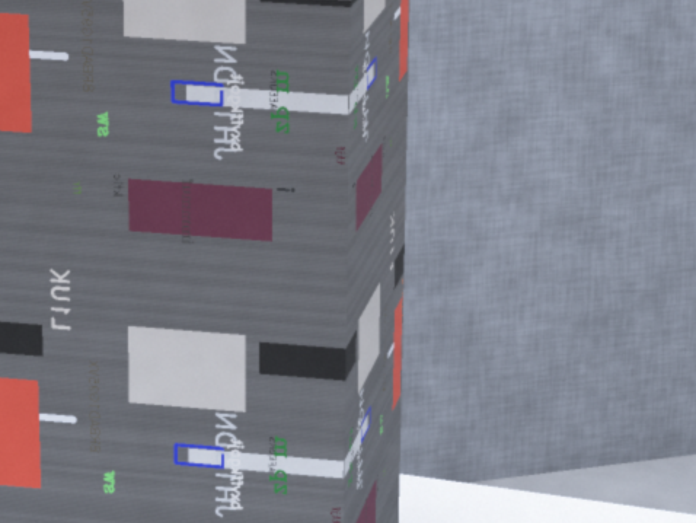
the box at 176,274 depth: 44.7 centimetres
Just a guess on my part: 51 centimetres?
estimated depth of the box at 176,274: 44.7 centimetres
